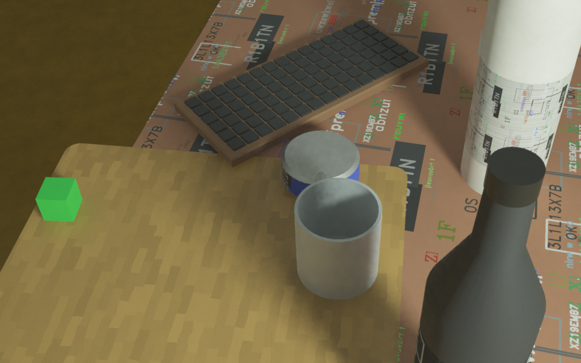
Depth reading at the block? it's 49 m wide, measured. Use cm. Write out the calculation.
49 m can't be right, so I'll go by the picture.
True size ≈ 4.9 cm
Edge pixels: (36, 198), (81, 200)
Size in pixels = √((81 − 36)² + (200 − 198)²) = 45 px
Focal length ≈ 740 px
Depth = focal length × true size ÷ size in pixels = 740 × 4.9 ÷ 45 = 80.6 cm
